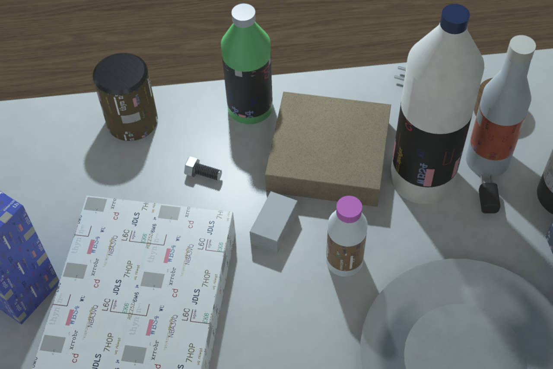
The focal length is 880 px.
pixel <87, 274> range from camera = 107.4 centimeters
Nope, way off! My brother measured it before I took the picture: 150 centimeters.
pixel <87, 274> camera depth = 150 centimeters
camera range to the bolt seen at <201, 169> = 167.2 centimeters
